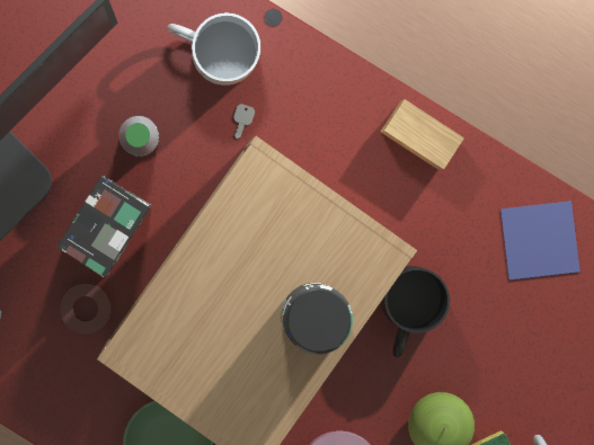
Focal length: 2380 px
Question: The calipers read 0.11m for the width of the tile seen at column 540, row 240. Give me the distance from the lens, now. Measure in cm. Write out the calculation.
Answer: Real size ≈ 11.0 cm (your figure)
Edge pixels: (505, 244), (575, 236)
Size in pixels = √((575 − 505)² + (244 − 236)²) = 70 px
Distance from the camera = focal length × real size ÷ size in pixels = 2380 × 11.0 ÷ 70 = 374.0 cm
